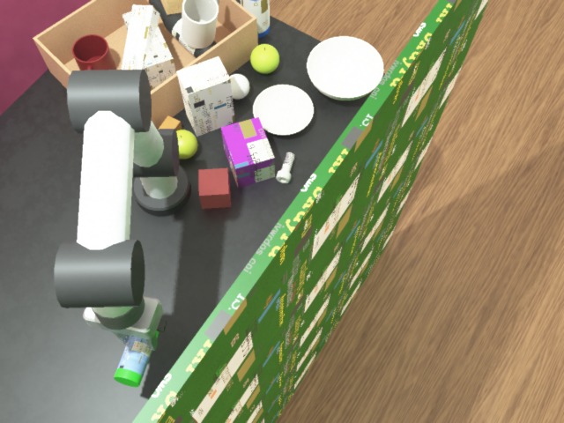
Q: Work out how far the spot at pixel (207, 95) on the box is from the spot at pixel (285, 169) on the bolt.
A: about 22.8 centimetres
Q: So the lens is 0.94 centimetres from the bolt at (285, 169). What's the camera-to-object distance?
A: That 0.94 centimetres doesn't fit this picture. I'd estimate 134.2 centimetres.
